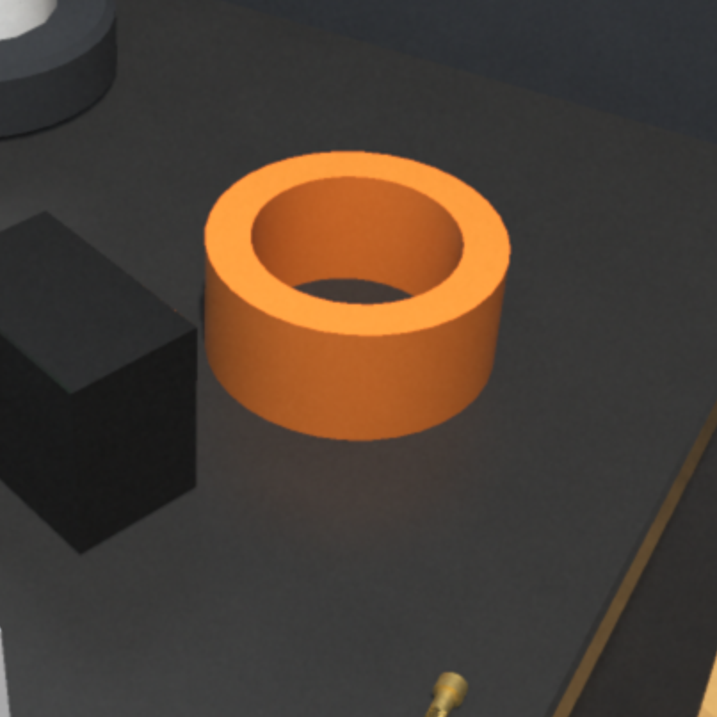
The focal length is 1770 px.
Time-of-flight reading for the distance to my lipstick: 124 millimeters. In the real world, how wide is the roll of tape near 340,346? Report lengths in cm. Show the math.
Distance ≈ 61.7 cm
Opposite edges: (205, 295), (502, 295)
Size in pixels = 502 − 205 = 297 px
Real size = distance × size in pixels / focal length = 61.7 × 297 / 1770 = 10.4 cm
